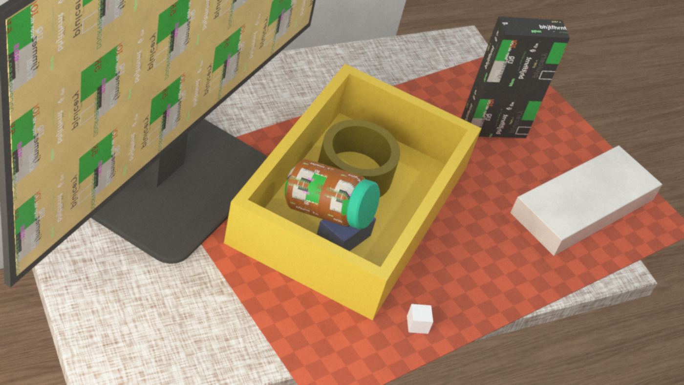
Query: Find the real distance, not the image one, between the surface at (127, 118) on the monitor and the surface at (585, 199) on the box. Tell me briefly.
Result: It's about 61.7 centimetres.
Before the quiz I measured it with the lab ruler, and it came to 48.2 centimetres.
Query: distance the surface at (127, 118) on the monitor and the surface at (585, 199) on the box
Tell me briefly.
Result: Based on your figure, 48.2 centimetres.
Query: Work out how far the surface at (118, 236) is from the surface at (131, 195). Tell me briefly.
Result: 4.5 centimetres
